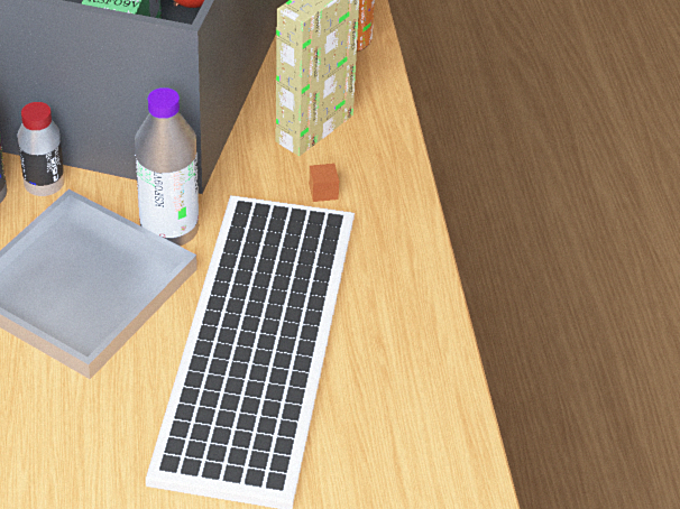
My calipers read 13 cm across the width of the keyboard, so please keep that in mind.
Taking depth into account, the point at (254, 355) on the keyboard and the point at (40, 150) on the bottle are 32 cm apart.
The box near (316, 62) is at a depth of 168 cm.
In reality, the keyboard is 13 cm wide.
